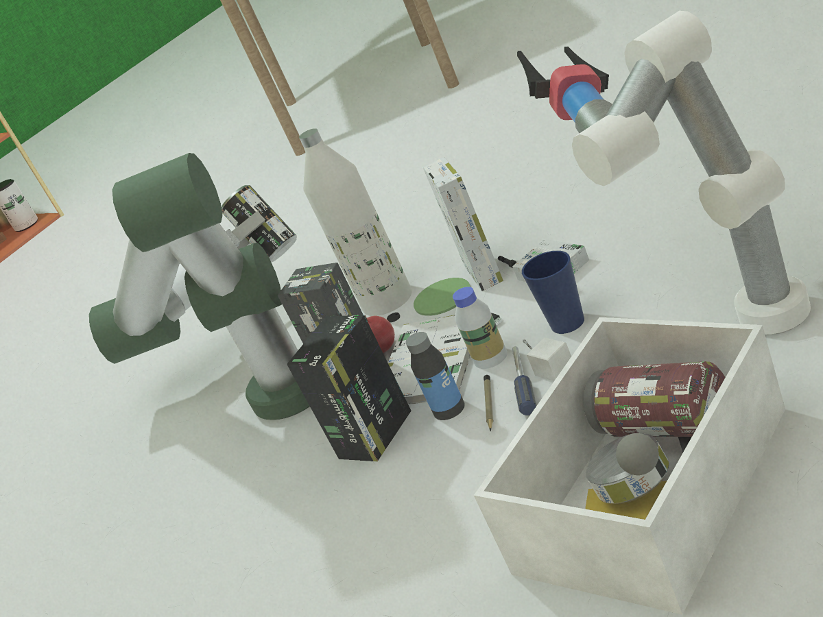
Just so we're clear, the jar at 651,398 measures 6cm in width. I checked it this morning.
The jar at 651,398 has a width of 6cm.
